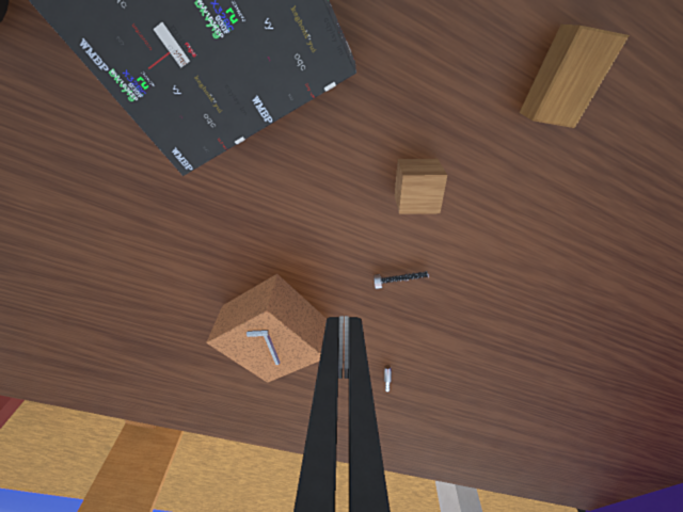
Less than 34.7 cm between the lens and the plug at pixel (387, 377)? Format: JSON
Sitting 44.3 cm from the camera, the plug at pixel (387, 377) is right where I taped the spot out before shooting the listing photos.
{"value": false}

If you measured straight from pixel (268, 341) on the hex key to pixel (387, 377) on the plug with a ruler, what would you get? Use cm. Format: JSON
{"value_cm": 20.3}

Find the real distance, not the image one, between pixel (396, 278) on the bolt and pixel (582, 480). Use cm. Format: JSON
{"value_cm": 77}

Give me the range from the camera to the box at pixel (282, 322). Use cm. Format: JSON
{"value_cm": 31.2}

